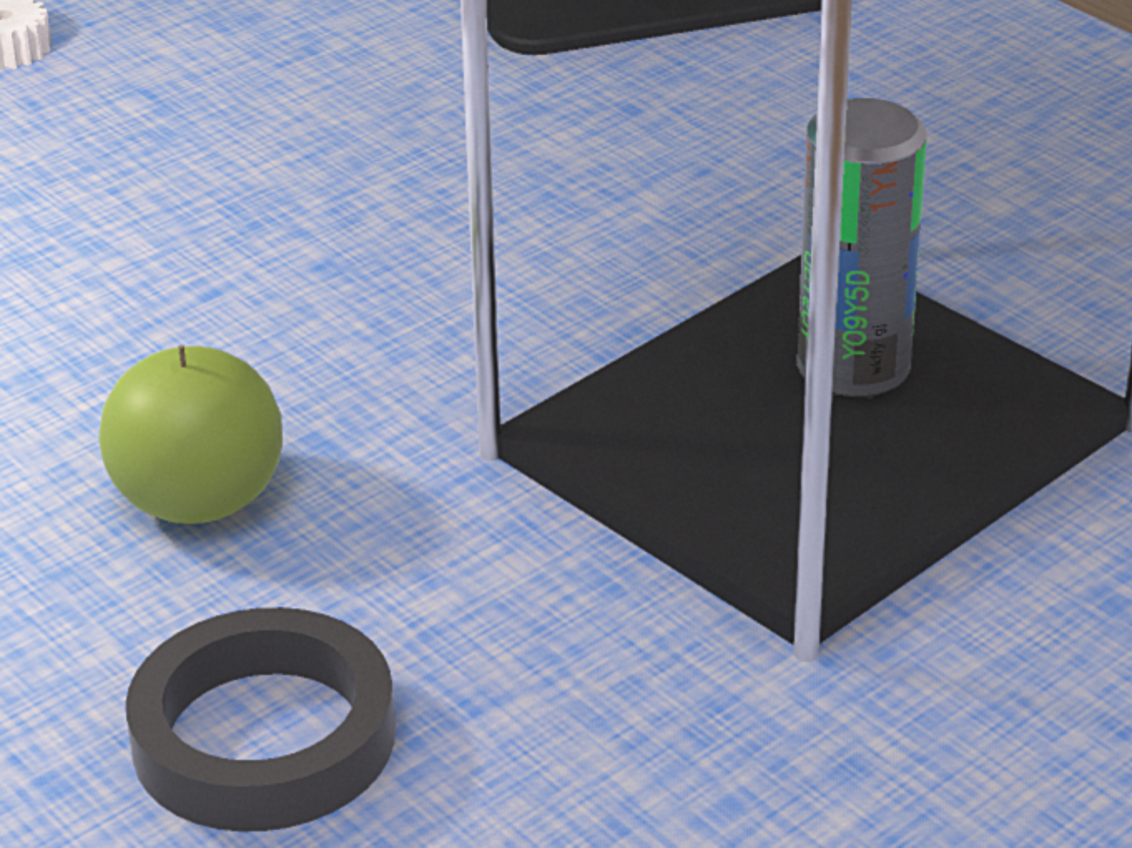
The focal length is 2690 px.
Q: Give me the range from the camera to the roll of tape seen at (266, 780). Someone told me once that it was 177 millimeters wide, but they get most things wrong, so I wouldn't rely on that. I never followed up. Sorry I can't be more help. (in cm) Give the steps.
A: Real span ≈ 10.2 cm
Edges: (128, 736), (392, 703)
Span in pixels = sqrt((392 - 128)^2 + (736 - 703)^2) = 266 px
Depth = focal length * real span / span in pixels = 2690 * 10.2 / 266 = 103.2 cm
